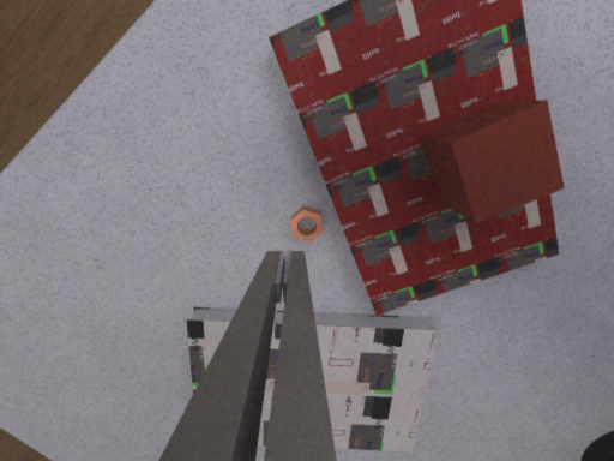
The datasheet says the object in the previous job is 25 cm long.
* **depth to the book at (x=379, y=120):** 23 cm.
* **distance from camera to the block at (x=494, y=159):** 19 cm.
